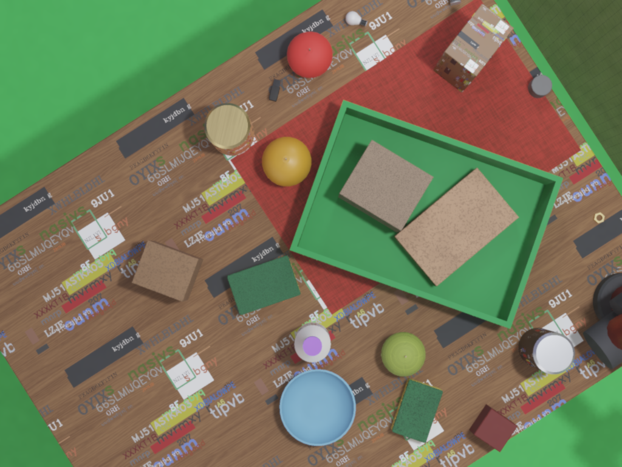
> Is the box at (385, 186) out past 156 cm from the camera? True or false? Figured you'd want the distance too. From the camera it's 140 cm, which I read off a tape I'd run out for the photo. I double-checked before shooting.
false
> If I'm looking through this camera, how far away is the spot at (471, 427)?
about 146 cm
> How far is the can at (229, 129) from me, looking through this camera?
about 139 cm
